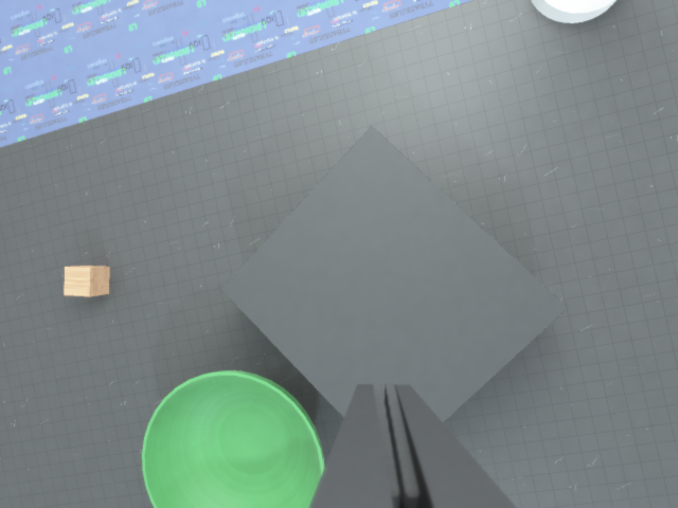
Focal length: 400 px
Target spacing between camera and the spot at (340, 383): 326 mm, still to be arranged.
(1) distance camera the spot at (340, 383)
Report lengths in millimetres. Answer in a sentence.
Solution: It's roughly 354 mm from the lens.
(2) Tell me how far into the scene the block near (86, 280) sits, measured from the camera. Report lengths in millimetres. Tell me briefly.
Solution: 441 mm, roughly.
